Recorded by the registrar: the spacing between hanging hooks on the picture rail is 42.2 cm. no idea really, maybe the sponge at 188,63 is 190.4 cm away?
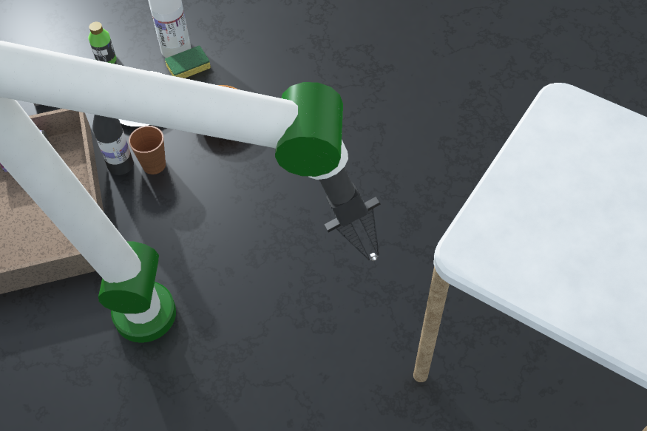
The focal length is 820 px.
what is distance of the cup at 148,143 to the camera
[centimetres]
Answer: 186 cm.
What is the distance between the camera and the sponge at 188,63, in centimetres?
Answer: 201.8 cm.
